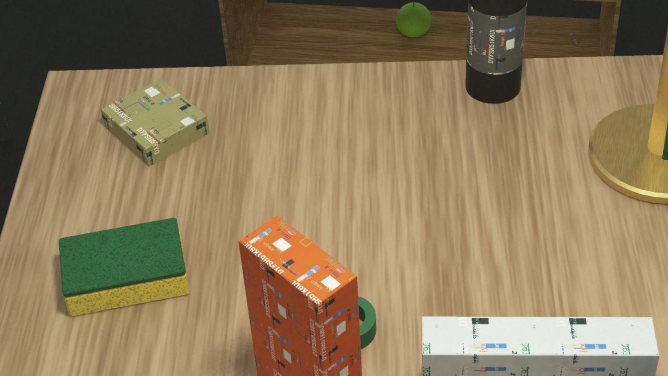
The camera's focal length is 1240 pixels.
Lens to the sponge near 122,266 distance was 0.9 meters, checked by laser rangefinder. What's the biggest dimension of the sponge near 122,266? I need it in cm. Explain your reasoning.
Depth ≈ 90.0 cm (given)
Endpoints: (61, 277), (183, 255)
Size in pixels = √((183 - 61)² + (277 - 255)²) = 124 px
Physical size = depth · size in pixels / focal length = 90.0 · 124 / 1240 = 9.0 cm
